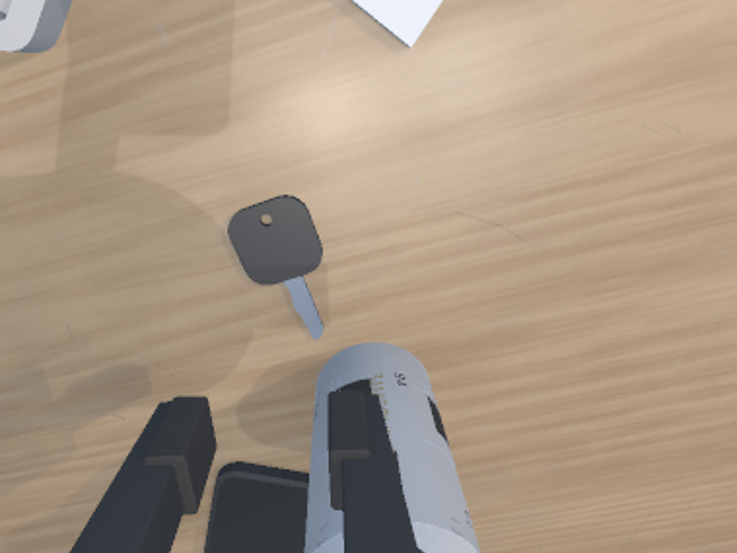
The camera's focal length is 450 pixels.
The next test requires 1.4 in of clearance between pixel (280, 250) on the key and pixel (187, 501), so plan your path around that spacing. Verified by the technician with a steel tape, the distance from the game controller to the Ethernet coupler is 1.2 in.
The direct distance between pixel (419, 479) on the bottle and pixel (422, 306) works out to 2.5 in.
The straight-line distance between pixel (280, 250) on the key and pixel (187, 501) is 3.4 in.
